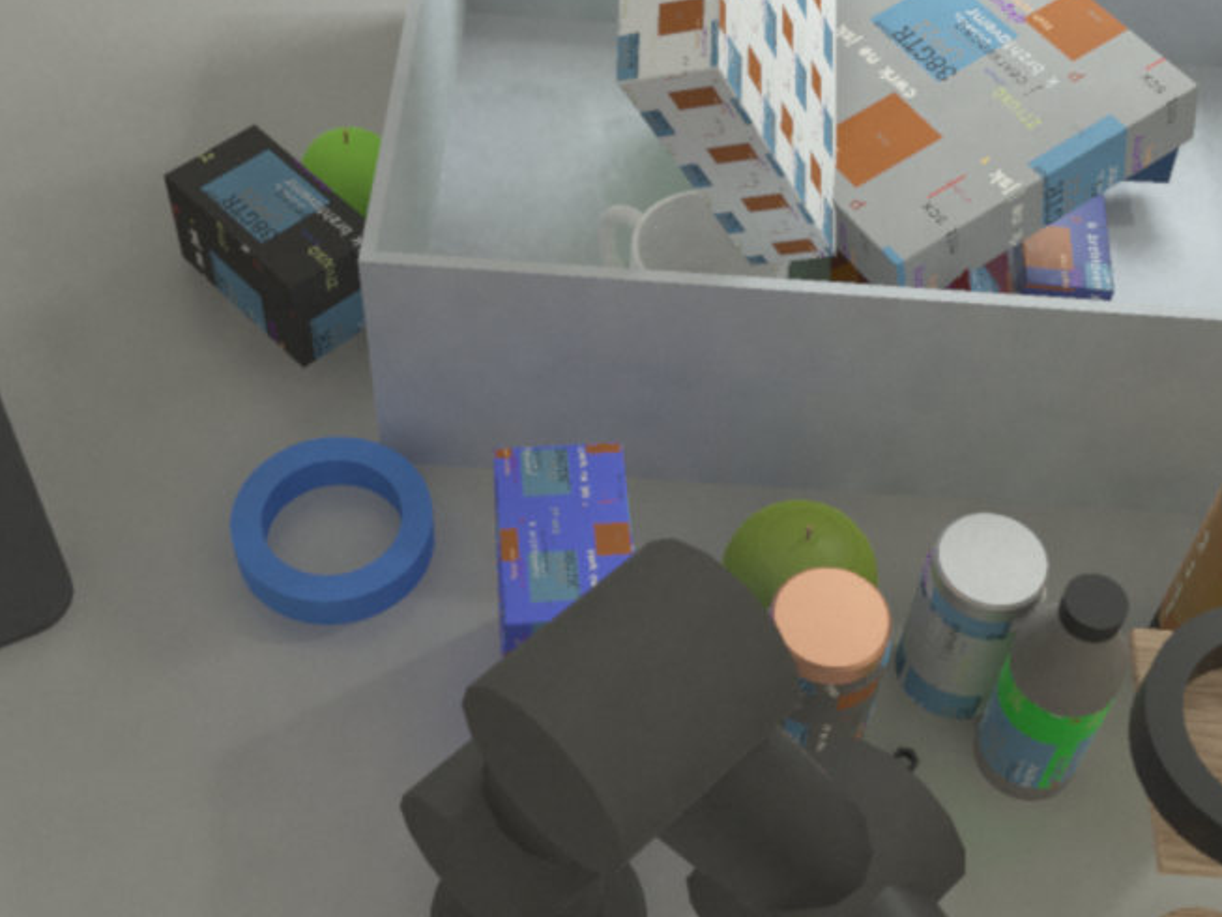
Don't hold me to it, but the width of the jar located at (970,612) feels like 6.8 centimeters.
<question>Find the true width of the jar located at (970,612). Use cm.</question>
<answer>The width across the jar located at (970,612) works out to 5.4 centimeters.</answer>
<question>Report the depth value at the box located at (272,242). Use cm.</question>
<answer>The box located at (272,242) has a depth from the camera of 102.7 centimeters.</answer>
